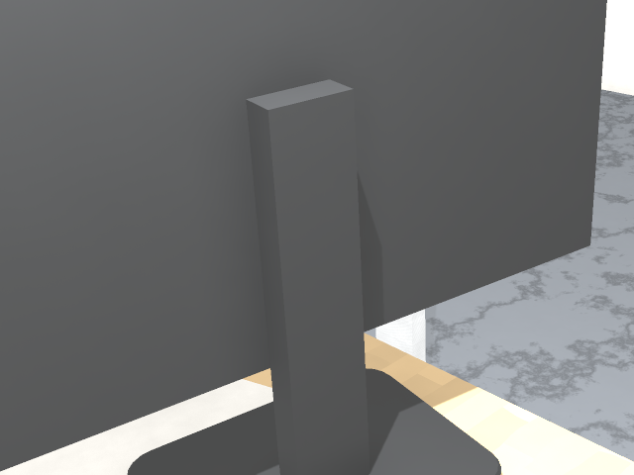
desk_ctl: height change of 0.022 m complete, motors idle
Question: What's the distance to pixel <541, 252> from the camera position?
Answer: 0.732 m

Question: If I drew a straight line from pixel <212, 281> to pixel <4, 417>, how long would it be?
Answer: 0.137 m

